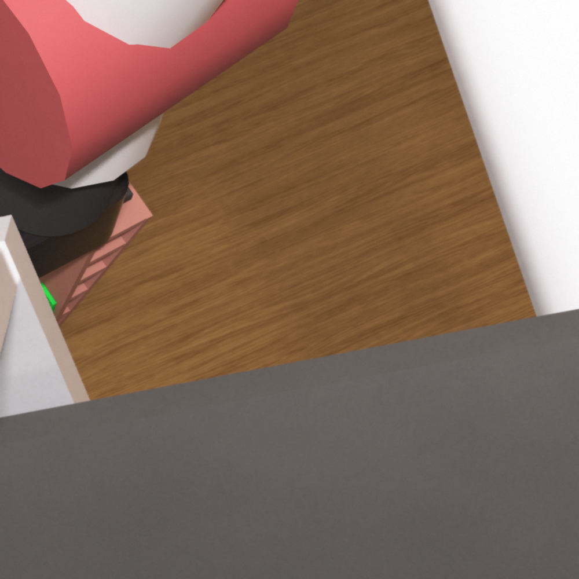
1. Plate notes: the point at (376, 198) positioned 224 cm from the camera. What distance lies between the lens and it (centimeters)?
224 cm.
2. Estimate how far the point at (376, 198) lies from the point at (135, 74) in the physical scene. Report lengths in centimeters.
178.4 cm.
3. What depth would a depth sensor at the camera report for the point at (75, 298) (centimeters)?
71.8 cm.
